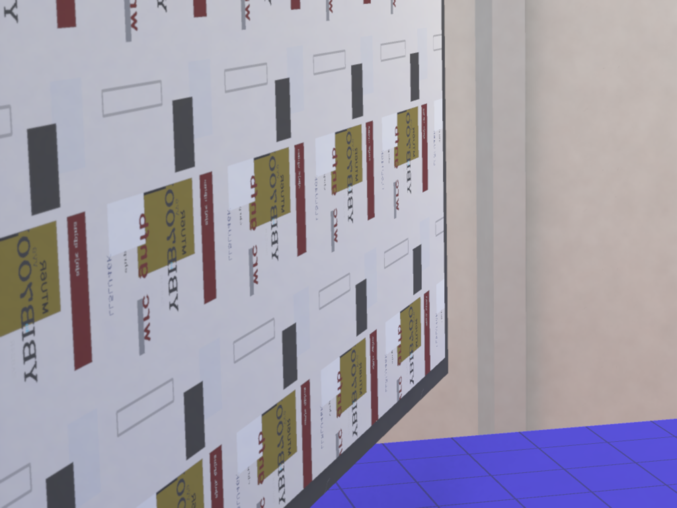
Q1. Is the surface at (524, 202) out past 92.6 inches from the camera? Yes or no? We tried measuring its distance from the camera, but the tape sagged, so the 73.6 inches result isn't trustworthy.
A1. yes

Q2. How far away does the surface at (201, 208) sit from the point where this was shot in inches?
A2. About 21.9 inches from the camera.

